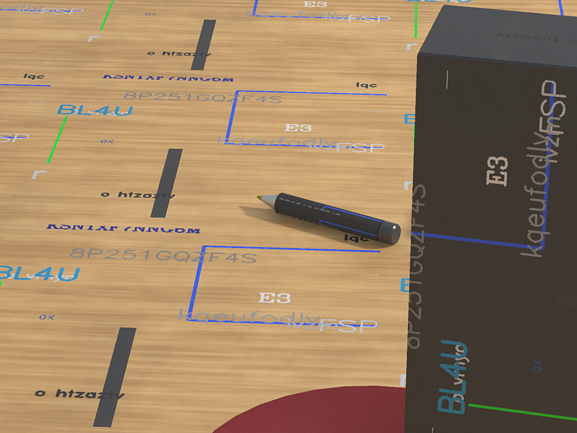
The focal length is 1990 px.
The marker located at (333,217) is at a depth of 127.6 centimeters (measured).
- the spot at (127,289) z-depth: 121.2 centimeters
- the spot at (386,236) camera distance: 125.8 centimeters
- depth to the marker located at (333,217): 127.6 centimeters
